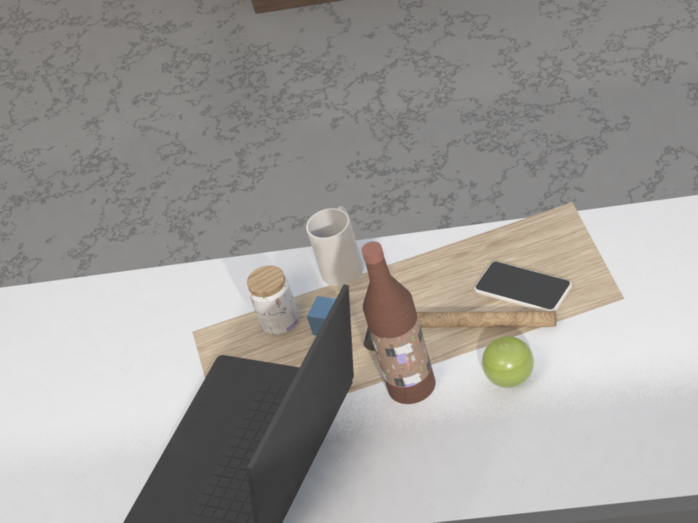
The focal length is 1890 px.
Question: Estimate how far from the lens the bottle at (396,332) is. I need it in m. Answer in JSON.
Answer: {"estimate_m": 2.8}

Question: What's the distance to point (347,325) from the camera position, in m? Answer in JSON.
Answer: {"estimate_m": 2.85}

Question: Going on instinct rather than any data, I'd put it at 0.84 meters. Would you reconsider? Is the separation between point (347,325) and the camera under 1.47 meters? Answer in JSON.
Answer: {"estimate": false}

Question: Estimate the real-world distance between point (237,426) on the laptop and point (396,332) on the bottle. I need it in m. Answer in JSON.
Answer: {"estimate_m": 0.32}

